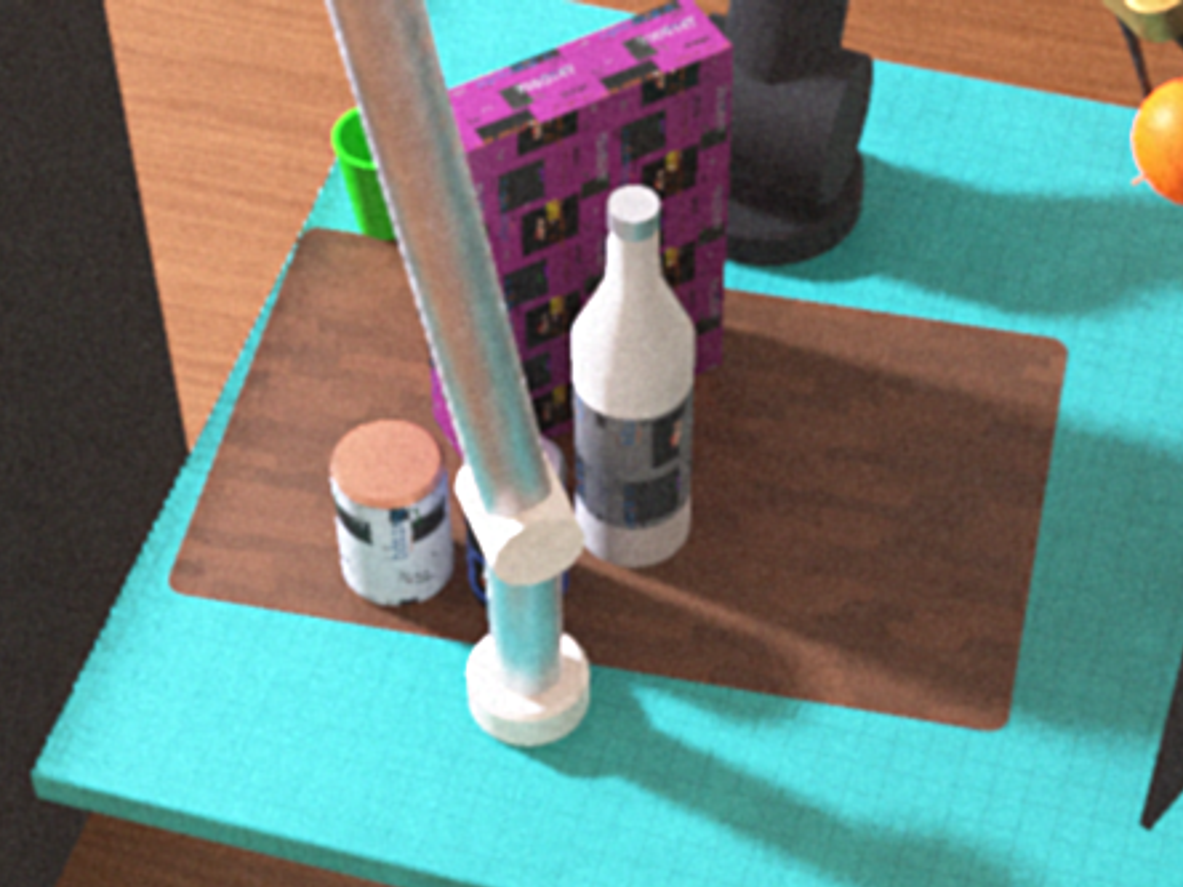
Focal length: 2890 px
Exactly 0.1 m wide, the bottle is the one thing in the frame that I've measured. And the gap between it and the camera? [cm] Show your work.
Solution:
Actual size = 10.0 cm (your figure)
Edges: (574, 376), (691, 376)
Size in the image = 691 − 574 = 117 px
Distance = focal length × actual size / size in the image = 2890 × 10.0 / 117 = 247.0 cm
